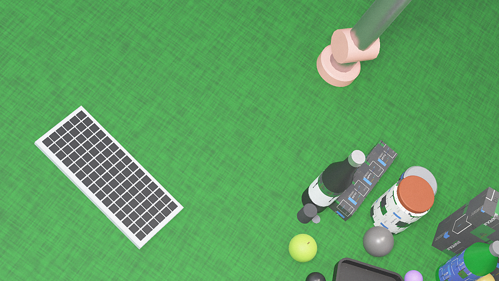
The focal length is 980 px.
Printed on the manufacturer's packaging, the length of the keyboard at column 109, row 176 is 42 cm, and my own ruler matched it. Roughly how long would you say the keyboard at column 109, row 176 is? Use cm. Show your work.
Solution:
Actual span ≈ 42.0 cm (given)
No estimate is needed, so the answer is 42.0 cm.
